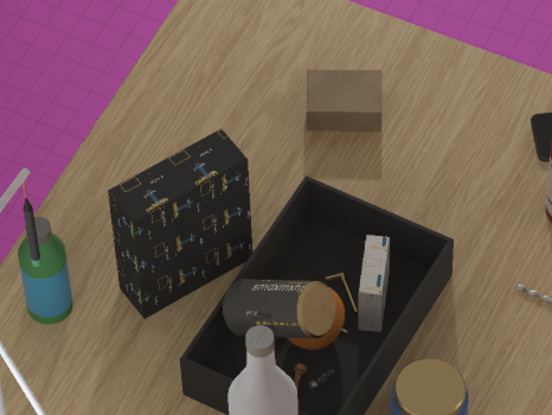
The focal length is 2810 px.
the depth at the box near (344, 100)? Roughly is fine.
The box near (344, 100) has a depth from the camera of 3.5 meters.

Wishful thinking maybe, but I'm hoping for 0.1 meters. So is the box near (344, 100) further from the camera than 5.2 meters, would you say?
no

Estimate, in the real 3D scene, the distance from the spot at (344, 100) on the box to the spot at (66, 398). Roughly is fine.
From the spot at (344, 100) on the box to the spot at (66, 398) it is 0.5 meters.

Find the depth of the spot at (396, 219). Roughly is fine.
Seen from the camera, the spot at (396, 219) lies at a depth of 3.3 meters.

